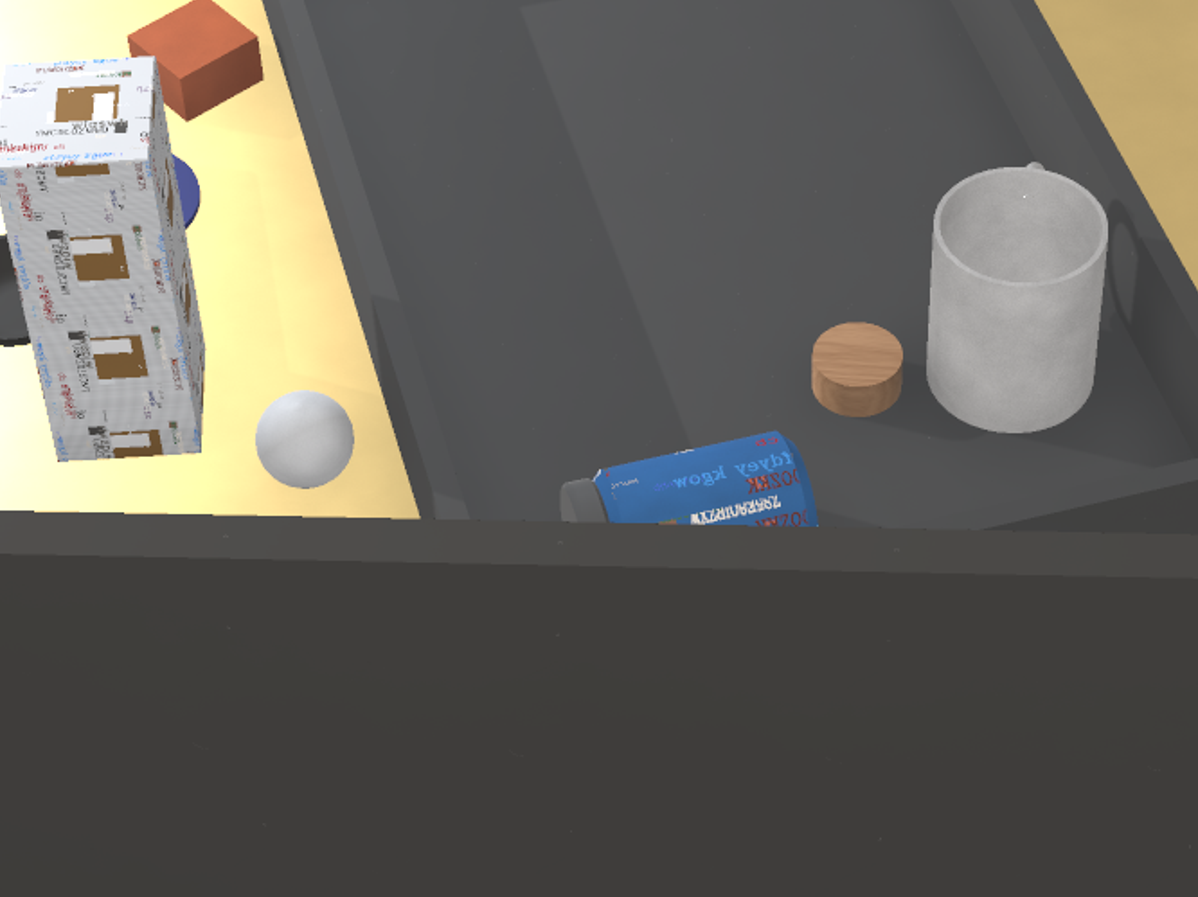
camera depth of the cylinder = 1.71 metres
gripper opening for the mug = 0.08 metres
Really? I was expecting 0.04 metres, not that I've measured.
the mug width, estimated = 0.08 metres
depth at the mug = 1.65 metres
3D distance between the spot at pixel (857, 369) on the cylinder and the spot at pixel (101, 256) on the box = 0.39 metres
